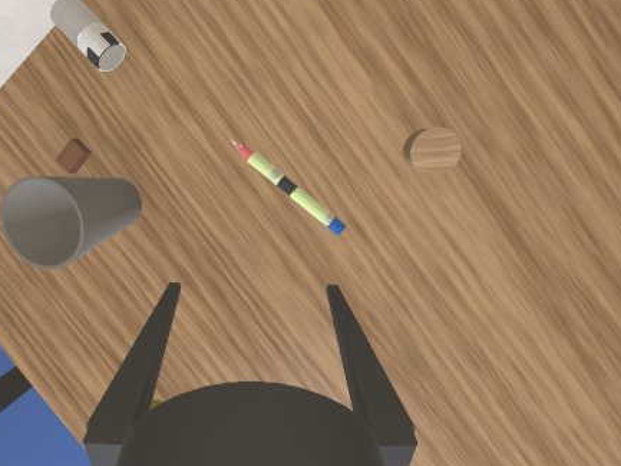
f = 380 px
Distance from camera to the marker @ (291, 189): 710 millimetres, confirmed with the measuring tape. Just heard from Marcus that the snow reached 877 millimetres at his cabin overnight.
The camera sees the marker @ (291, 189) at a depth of 710 millimetres.
